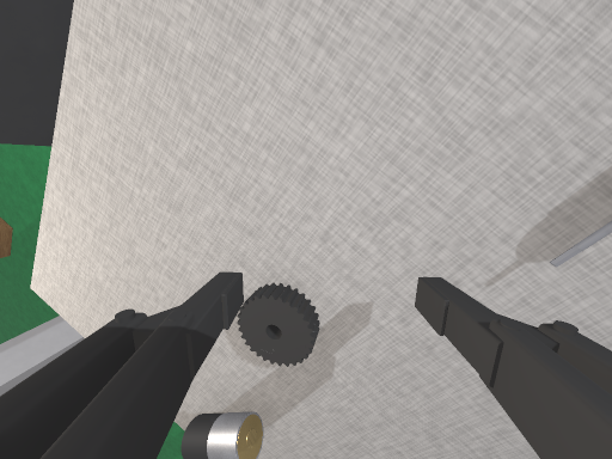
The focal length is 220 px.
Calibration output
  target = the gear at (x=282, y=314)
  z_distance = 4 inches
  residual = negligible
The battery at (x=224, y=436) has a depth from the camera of 5.1 inches.
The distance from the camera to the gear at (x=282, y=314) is 4 inches.
